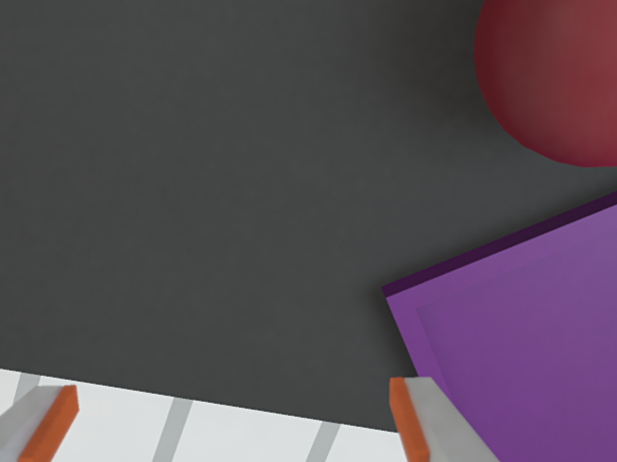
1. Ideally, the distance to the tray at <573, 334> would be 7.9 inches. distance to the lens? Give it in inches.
9.5 inches
